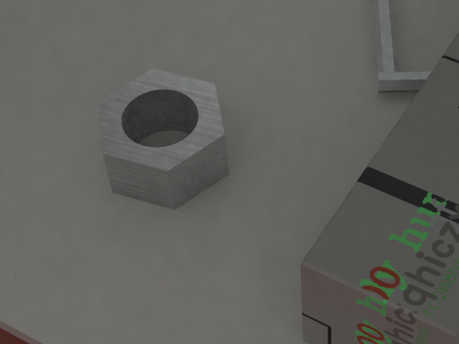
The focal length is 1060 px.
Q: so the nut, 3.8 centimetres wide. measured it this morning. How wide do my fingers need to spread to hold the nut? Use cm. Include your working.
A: Actual span = 3.8 cm, as given
Answer: 3.8 cm
